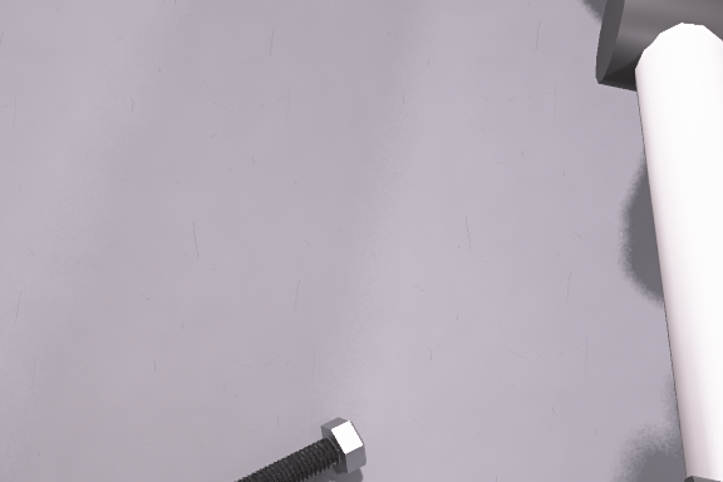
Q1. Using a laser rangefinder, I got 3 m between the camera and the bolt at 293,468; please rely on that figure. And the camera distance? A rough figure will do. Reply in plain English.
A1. Based on your figure, 3 m.

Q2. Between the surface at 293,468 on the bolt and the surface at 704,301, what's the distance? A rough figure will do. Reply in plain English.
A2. 0.6 m

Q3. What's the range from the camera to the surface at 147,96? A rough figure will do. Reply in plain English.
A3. 3.1 m from the camera.

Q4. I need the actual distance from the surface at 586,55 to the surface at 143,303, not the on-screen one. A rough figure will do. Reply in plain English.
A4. 0.4 m

